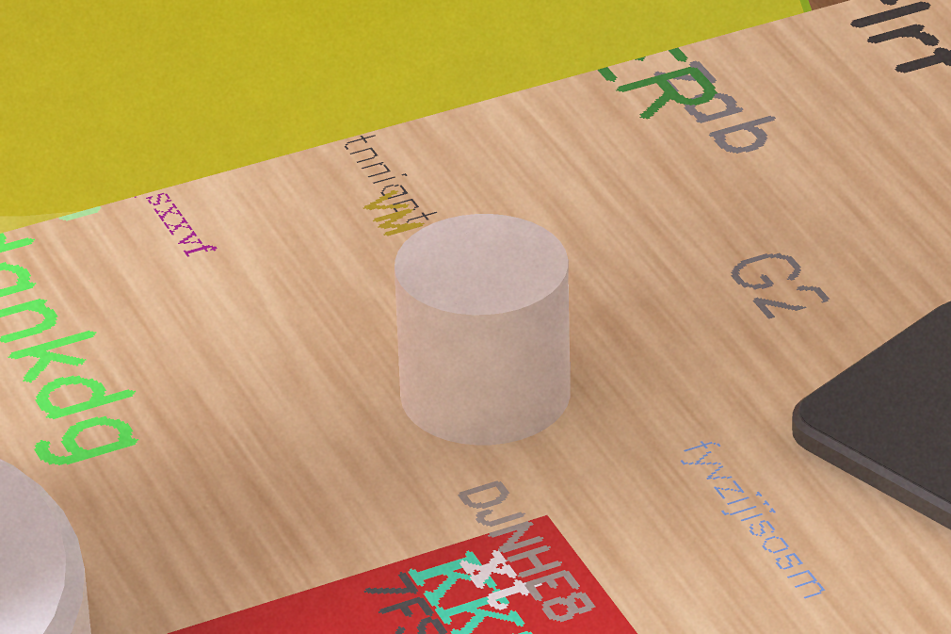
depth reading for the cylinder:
1.12 meters
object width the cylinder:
0.044 meters
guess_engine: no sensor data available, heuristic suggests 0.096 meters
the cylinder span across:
0.044 meters
